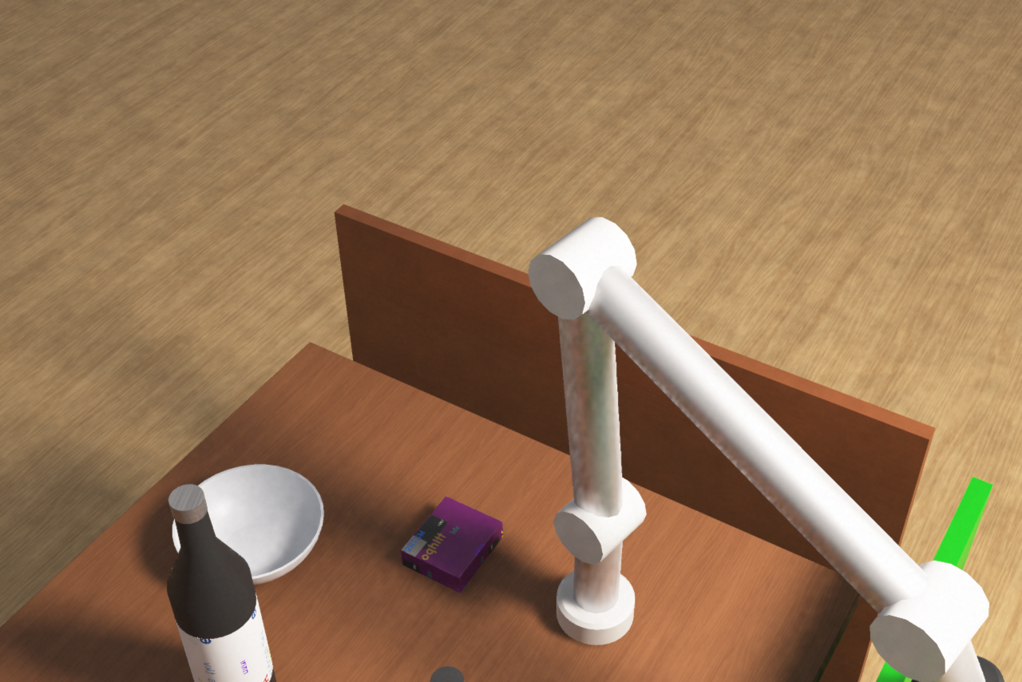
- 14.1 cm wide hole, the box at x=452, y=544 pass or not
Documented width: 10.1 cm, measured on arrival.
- yep
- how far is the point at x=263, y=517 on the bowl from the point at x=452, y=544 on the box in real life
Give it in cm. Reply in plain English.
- A string stretched from the point at x=452, y=544 on the box to the point at x=263, y=517 on the bowl would measure 28.2 cm.
